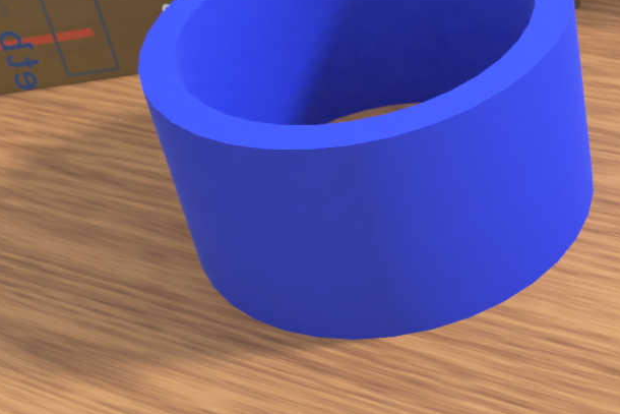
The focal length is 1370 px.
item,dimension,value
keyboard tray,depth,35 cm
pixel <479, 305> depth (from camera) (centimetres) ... 27.6
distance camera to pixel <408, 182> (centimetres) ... 25.4
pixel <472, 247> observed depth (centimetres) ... 26.7
